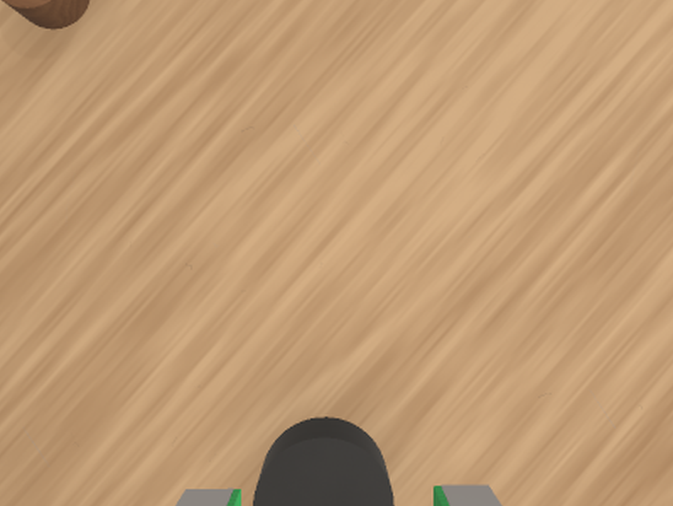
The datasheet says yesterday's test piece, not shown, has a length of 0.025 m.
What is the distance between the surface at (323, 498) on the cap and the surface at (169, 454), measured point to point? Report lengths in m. 0.08 m
